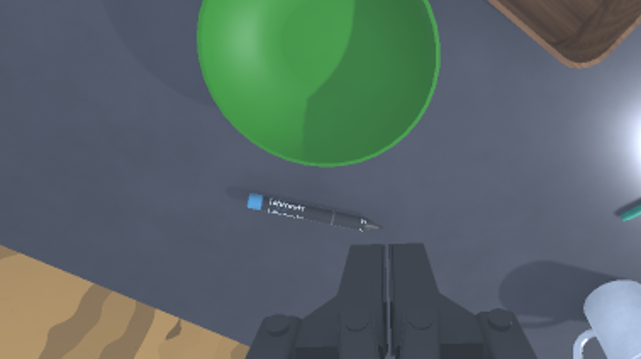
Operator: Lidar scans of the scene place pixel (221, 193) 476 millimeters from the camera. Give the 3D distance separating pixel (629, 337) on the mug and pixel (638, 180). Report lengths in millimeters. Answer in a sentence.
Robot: The vector from pixel (629, 337) on the mug to pixel (638, 180) has a length of 163 millimeters.
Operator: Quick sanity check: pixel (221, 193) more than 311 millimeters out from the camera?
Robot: Yes
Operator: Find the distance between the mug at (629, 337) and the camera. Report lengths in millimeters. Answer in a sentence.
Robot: The depth of the mug at (629, 337) is 431 millimeters.
